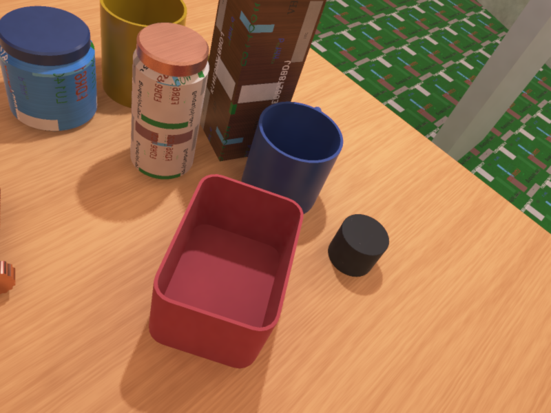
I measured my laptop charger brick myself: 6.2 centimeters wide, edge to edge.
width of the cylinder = 4.8 centimeters
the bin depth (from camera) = 43.9 centimeters
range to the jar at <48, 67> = 43.6 centimeters
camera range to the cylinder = 45.1 centimeters
